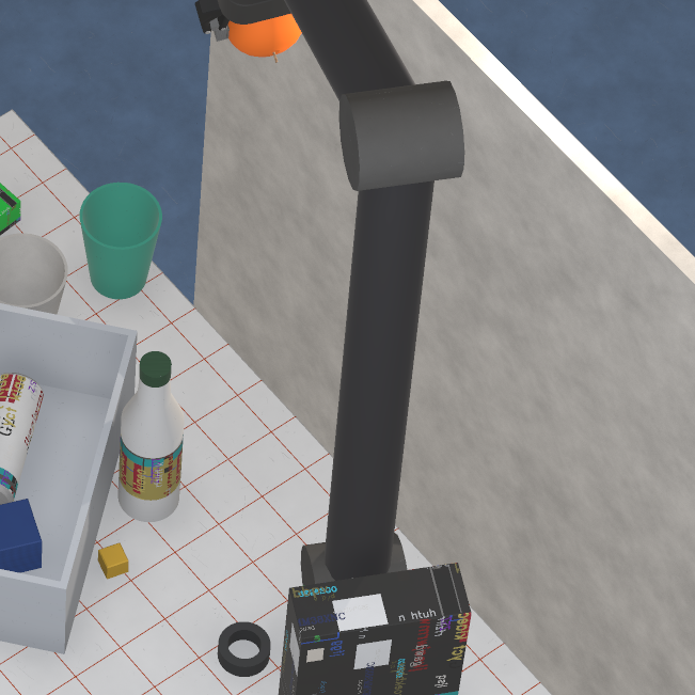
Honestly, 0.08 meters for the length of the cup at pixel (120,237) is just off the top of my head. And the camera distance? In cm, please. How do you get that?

Physical size: about 11.7 cm
Opposite edges: (121, 183), (121, 298)
Size in pixels = 298 - 183 = 115 px
Focal length: about 4740 px
Distance = focal length * physical size / size in pixels = 4740 * 11.7 / 115 = 482.2 cm
